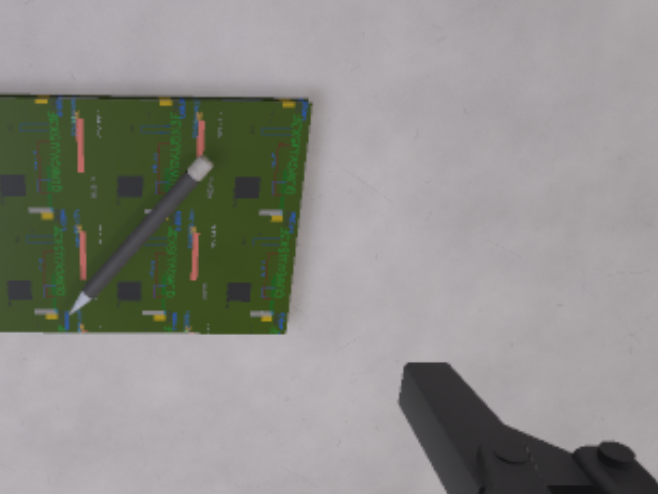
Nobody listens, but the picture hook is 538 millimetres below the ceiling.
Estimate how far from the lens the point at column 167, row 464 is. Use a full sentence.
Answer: Measured from the camera, the point at column 167, row 464 is 447 millimetres away.
